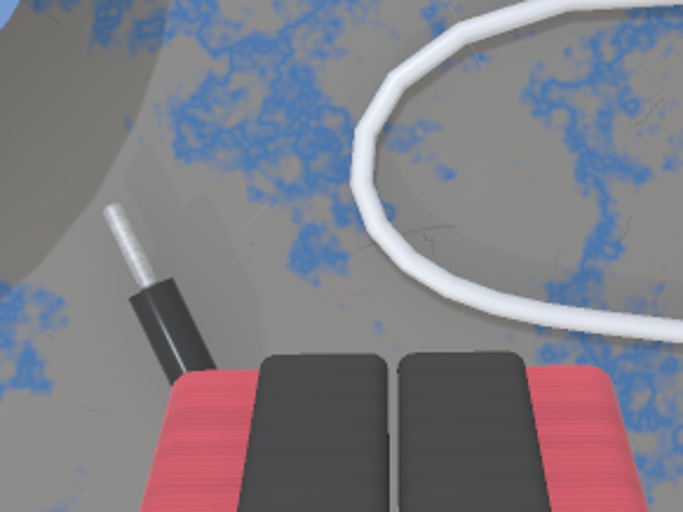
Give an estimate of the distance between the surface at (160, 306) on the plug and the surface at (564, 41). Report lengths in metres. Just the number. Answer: 0.099
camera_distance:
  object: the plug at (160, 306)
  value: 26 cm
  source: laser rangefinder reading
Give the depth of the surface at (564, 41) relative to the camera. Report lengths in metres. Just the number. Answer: 0.278
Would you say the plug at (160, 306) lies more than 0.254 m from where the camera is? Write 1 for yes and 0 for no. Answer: 1
